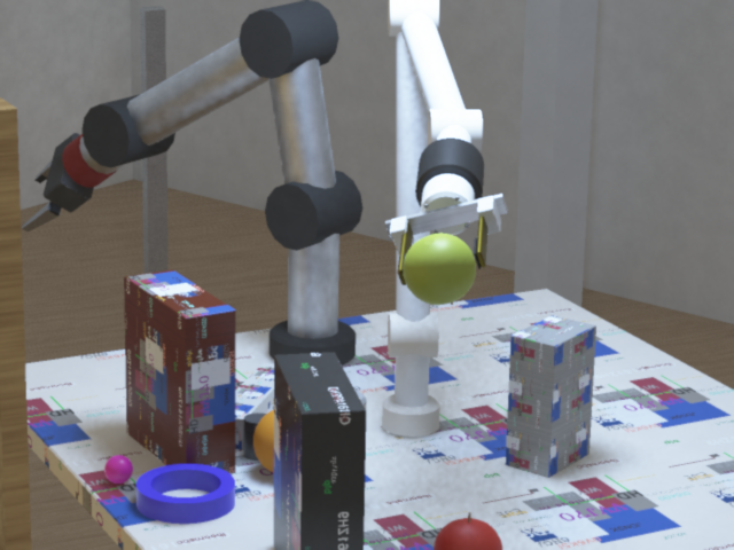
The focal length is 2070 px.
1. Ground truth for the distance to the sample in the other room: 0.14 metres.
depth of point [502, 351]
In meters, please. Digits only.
2.74
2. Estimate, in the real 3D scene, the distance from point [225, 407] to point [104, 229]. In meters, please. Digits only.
4.14
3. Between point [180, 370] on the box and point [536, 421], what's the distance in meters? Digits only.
0.4
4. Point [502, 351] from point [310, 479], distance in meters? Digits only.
0.82
